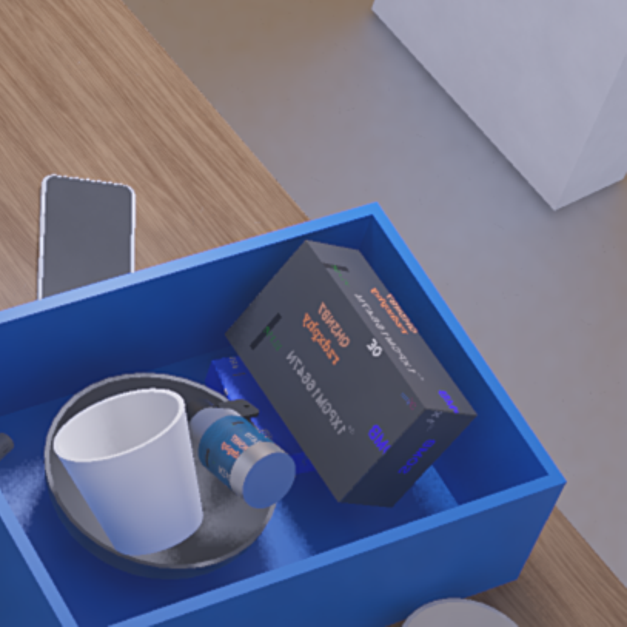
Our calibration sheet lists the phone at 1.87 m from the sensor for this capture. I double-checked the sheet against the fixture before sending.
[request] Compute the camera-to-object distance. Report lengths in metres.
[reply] 1.87 m
